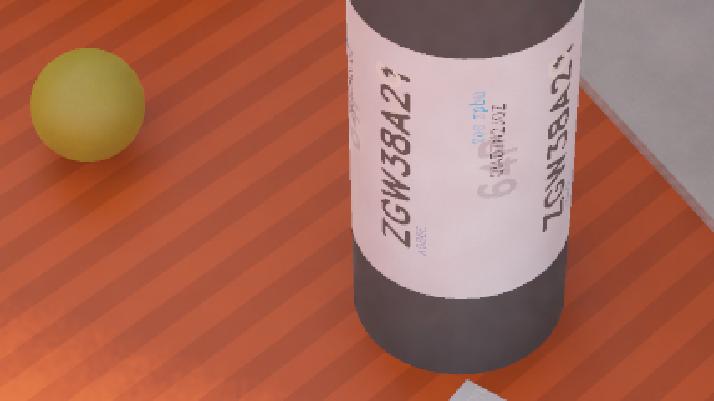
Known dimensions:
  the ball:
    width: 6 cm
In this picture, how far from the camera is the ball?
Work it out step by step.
True span ≈ 6.0 cm (as stated)
Edges: (30, 105), (144, 105)
Span in pixels = 144 - 30 = 114 px
Focal length ≈ 2260 px
Distance from the camera = focal length · true span / span in pixels = 2260 · 6.0 / 114 = 118.9 cm
